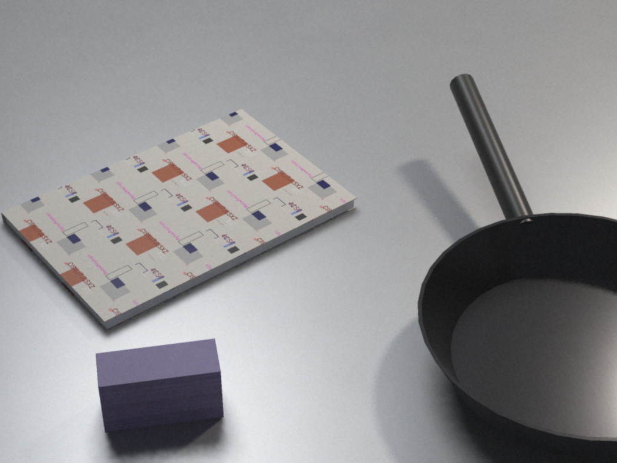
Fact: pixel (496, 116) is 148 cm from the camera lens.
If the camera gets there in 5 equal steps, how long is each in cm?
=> Going by the figure you gave, it's 29.6 cm.
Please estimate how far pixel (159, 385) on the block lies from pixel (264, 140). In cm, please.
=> I get 40.4 cm.
